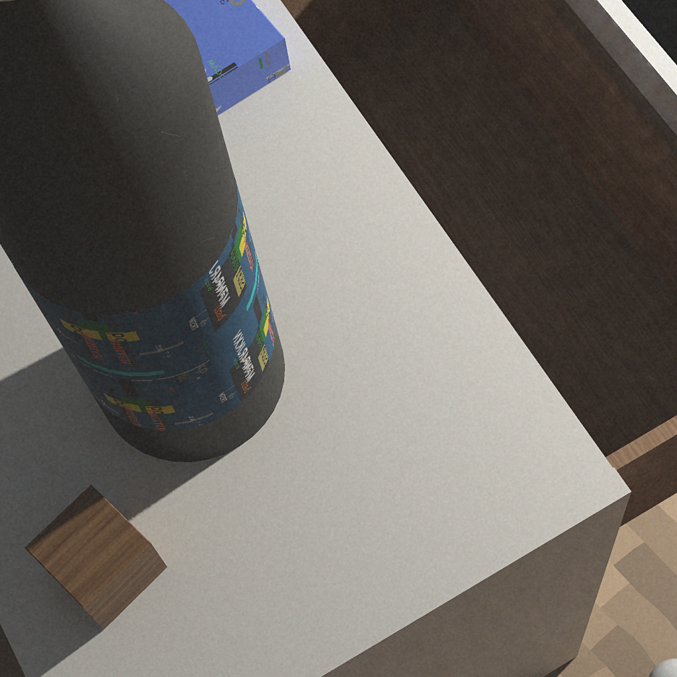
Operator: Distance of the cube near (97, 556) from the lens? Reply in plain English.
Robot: Approximately 59.8 centimeters.
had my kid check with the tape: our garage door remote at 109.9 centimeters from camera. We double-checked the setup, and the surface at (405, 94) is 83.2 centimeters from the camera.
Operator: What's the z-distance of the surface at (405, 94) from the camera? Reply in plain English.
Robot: You said it's 83.2 centimeters.
